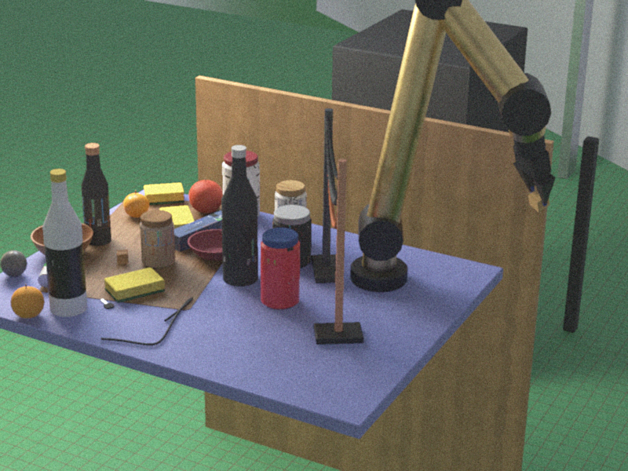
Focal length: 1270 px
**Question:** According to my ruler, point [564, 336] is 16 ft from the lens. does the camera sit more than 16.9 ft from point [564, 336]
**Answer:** no

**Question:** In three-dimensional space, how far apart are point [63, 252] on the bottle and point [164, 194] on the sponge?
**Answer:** 2.2 ft

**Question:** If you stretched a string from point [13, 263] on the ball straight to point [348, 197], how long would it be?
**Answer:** 3.4 ft

